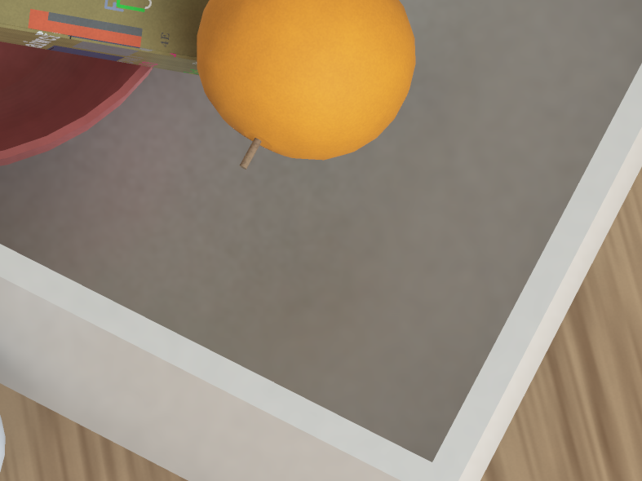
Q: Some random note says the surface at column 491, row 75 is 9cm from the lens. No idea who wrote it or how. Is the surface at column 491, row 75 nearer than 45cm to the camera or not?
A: Nope
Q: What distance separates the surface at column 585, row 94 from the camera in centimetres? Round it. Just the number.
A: 82
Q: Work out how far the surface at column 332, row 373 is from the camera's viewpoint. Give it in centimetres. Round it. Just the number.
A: 78
